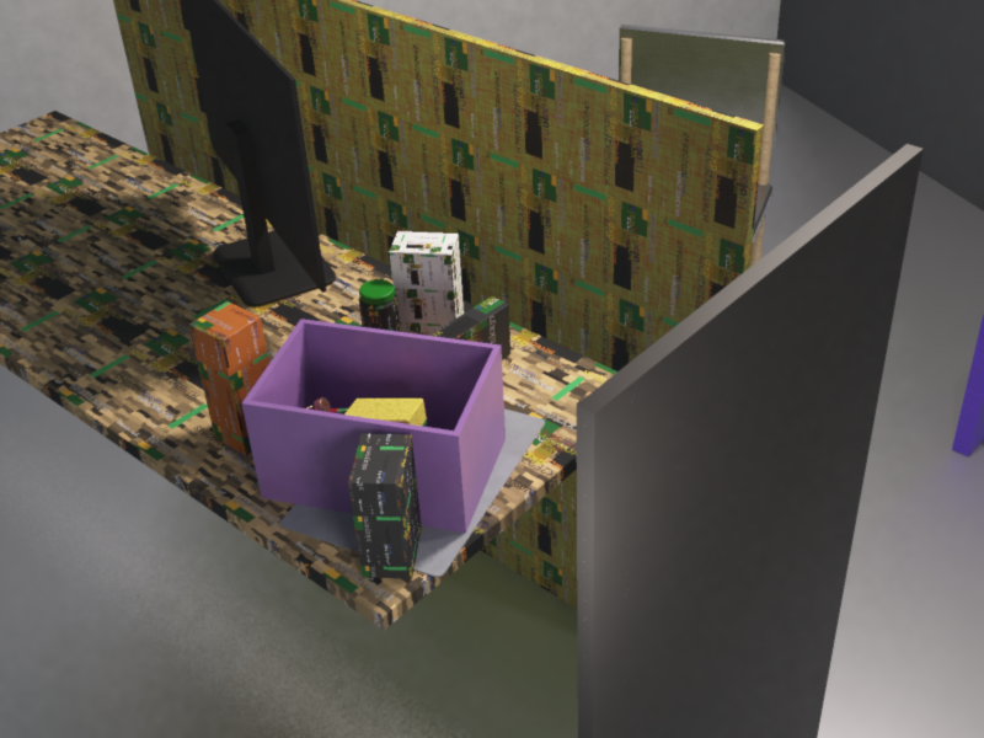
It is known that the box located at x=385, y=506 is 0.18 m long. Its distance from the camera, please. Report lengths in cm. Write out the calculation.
Actual size = 18.0 cm (given)
Endpoints: (377, 434), (392, 577)
Apparent size = √((392 - 377)² + (577 - 434)²) = 144 px
Focal length ≈ 1250 px
Depth = focal length · actual size / apparent size = 1250 · 18.0 / 144 = 156.2 cm
